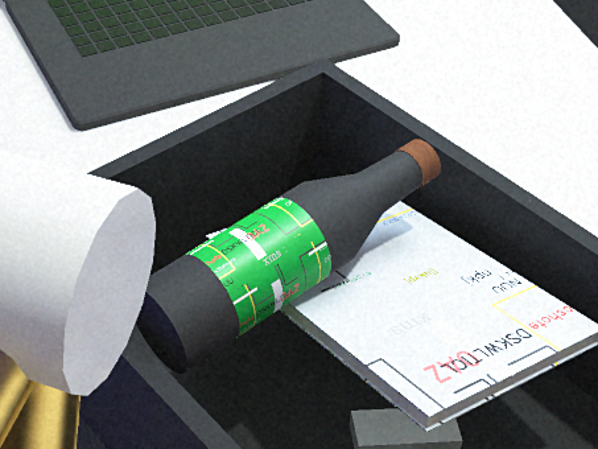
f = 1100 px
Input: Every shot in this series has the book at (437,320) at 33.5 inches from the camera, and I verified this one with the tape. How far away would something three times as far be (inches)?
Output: 100.5
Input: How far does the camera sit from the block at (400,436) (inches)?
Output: 35.2
